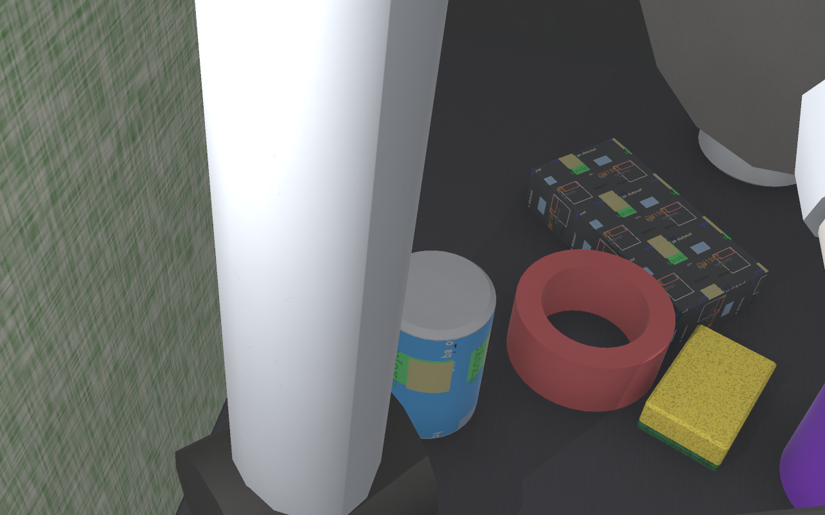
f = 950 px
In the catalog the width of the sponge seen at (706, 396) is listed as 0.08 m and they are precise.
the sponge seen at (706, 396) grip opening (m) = 0.08
